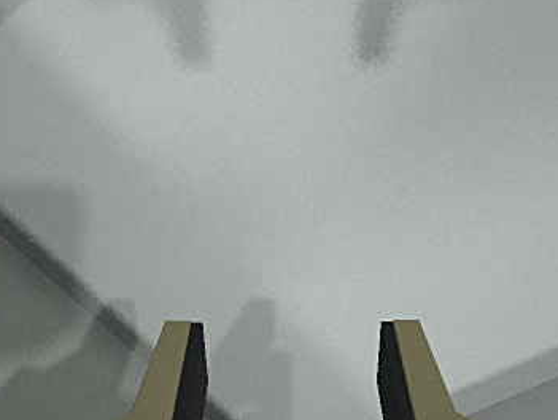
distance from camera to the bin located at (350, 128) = 19.5 cm
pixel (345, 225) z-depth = 21.5 cm
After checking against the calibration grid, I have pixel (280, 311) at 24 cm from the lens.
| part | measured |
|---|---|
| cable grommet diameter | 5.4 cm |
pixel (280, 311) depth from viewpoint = 24 cm
